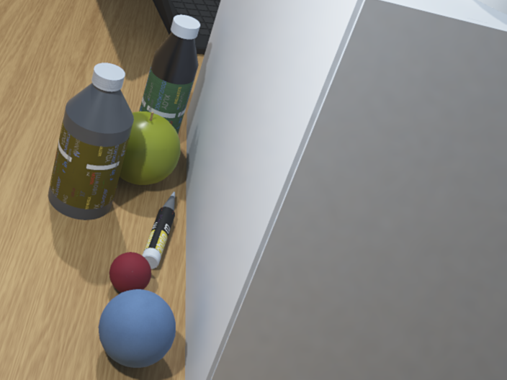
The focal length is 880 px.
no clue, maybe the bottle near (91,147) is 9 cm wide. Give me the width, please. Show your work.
Depth ≈ 86.8 cm
Endpoints: (60, 133), (126, 149)
Apparent size = √((126 - 60)² + (149 - 133)²) = 68 px
Real size = depth × apparent size / focal length = 86.8 × 68 / 880 = 6.7 cm
